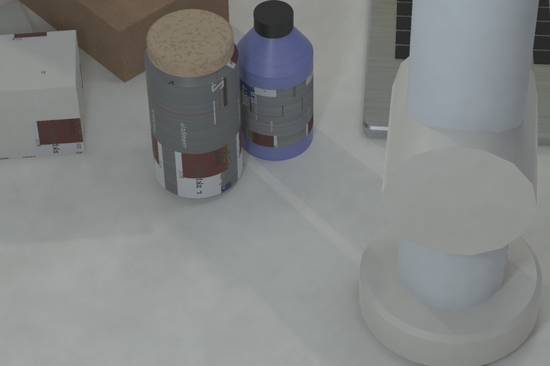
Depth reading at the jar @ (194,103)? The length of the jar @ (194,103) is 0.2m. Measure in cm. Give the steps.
Actual span = 20.0 cm, as given
Opposite edges: (188, 9), (199, 197)
Span in the image = √((199 - 188)² + (197 - 9)²) = 188 px
Focal length ≈ 1660 px
Distance from the camera = focal length · actual span / span in the image = 1660 · 20.0 / 188 = 176.6 cm
